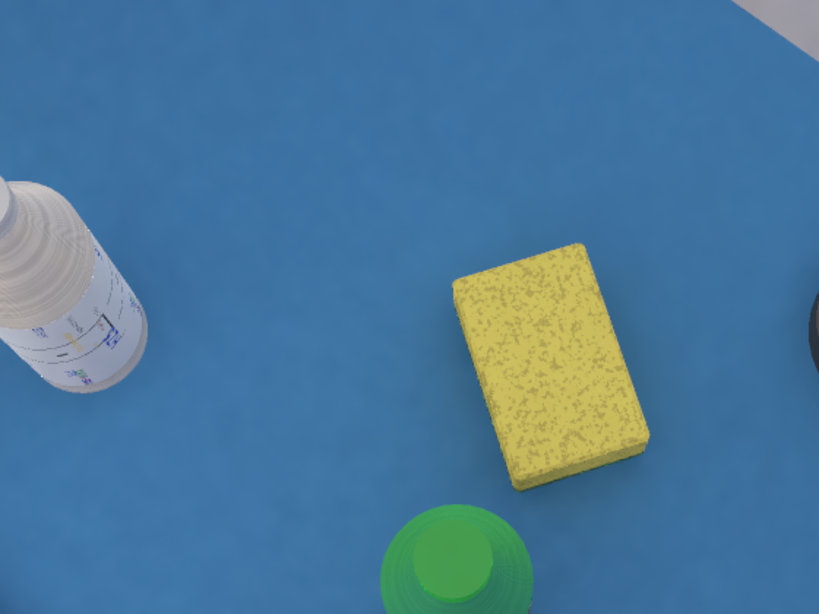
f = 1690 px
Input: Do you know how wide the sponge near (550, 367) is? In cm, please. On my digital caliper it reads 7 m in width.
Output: Roughly 7 cm. The 7 m figure must have the wrong number or unit.
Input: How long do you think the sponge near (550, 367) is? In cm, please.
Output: about 11 cm
